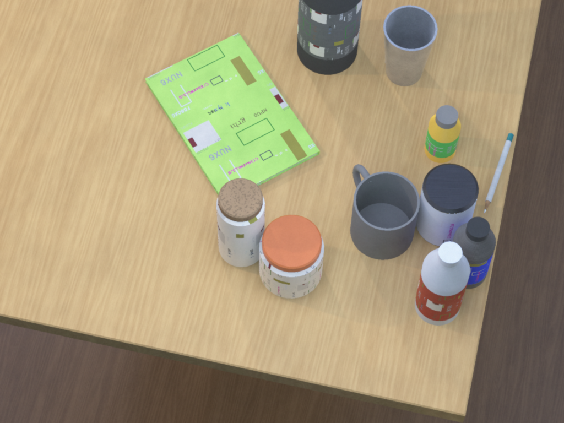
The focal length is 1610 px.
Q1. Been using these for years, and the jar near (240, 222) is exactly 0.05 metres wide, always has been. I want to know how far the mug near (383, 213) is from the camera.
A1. 1.83 metres.

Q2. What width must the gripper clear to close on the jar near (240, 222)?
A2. 0.05 metres.

